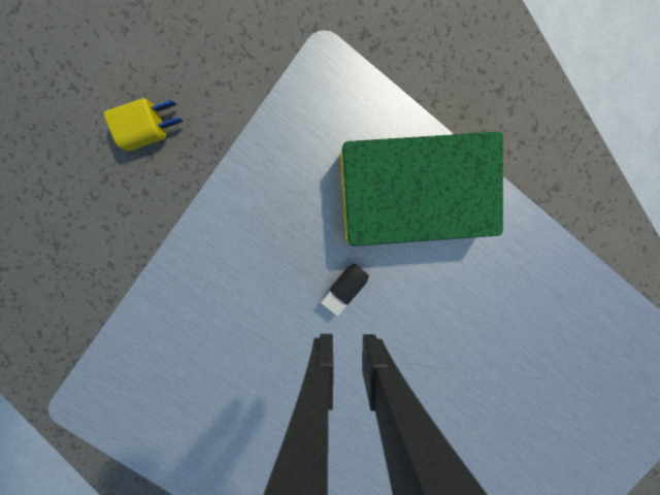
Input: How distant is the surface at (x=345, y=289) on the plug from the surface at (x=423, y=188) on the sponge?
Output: 95 mm
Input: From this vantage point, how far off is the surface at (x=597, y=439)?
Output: 256 mm
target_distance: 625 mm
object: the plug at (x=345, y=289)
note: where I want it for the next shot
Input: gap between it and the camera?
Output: 218 mm
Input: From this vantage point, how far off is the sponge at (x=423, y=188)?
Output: 196 mm
